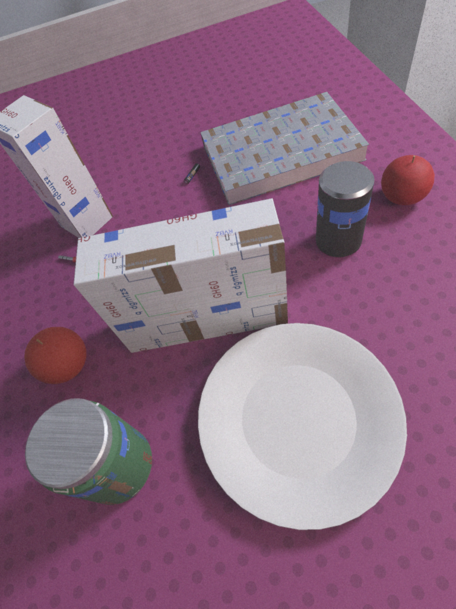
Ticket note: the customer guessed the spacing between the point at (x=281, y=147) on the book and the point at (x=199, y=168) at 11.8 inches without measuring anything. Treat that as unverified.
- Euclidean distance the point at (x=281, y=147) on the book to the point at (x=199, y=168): 5.9 inches
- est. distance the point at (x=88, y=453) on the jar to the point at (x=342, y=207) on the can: 15.3 inches
